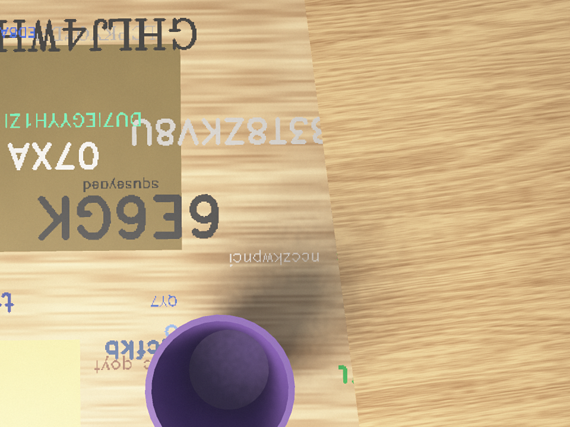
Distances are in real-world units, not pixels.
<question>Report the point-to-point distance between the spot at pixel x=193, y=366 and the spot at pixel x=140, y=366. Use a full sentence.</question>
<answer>The Euclidean distance from the spot at pixel x=193, y=366 to the spot at pixel x=140, y=366 measures 29 mm.</answer>
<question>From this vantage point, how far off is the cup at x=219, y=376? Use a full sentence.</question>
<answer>The depth of the cup at x=219, y=376 is 552 mm.</answer>
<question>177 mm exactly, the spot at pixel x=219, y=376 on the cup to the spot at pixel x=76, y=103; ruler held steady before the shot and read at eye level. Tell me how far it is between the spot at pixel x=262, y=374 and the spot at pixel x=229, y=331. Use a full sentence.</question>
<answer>Going straight from the spot at pixel x=262, y=374 to the spot at pixel x=229, y=331 covers 31 mm.</answer>
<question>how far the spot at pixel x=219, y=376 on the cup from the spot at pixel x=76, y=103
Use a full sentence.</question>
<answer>A string stretched from the spot at pixel x=219, y=376 on the cup to the spot at pixel x=76, y=103 would measure 177 mm.</answer>
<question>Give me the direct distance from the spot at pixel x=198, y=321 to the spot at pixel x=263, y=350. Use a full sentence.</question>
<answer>The spot at pixel x=198, y=321 and the spot at pixel x=263, y=350 are 88 mm apart.</answer>
